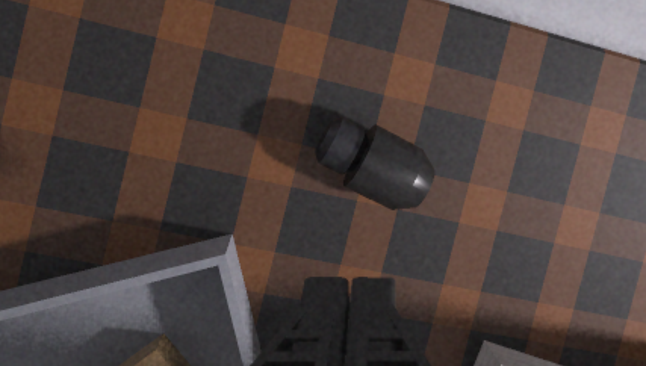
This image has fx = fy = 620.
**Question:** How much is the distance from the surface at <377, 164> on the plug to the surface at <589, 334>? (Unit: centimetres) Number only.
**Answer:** 11.9

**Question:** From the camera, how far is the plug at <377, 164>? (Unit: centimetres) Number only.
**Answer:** 20

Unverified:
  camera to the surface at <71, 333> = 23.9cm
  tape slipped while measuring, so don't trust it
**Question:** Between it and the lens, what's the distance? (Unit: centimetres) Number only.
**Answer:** 22.7

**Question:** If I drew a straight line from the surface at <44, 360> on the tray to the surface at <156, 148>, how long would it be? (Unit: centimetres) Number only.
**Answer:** 7.9

